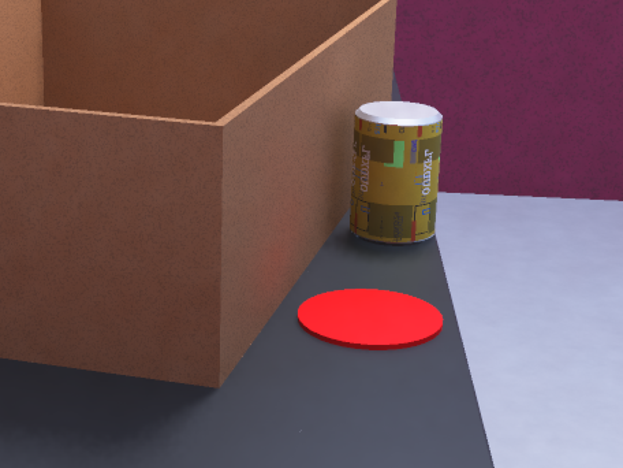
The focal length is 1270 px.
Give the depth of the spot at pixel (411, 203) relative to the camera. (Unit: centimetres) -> 106.1 cm
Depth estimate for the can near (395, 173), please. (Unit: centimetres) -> 105.1 cm
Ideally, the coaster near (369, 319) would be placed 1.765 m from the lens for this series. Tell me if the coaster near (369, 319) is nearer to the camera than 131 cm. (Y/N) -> Y
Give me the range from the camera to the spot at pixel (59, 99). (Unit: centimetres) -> 142.2 cm
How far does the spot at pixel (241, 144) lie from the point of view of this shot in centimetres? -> 79.2 cm
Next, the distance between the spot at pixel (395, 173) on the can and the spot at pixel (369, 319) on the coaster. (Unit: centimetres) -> 18.2 cm
